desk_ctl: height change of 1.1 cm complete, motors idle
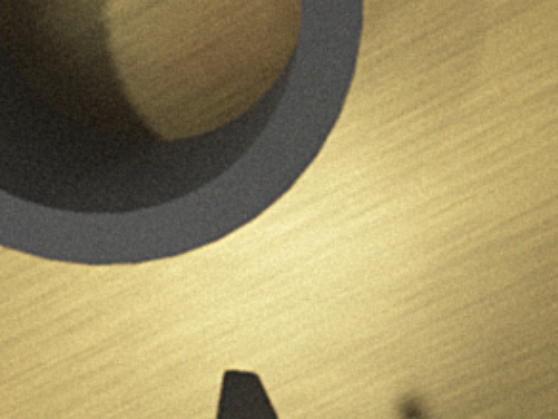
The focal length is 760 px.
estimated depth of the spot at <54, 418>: 22 cm
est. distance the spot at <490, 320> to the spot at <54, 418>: 12.3 cm
